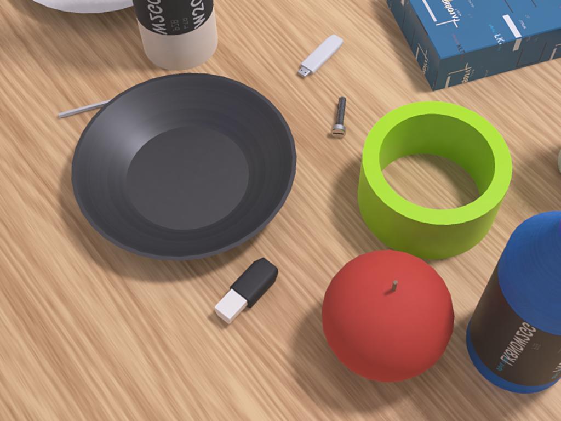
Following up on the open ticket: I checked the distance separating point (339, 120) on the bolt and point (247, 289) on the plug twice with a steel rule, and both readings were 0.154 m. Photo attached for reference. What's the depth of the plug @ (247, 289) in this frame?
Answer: The depth is 0.523 m.
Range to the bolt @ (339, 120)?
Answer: The camera is 0.597 m from the bolt @ (339, 120).
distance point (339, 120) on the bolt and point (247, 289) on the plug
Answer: The stated value is 0.154 m.
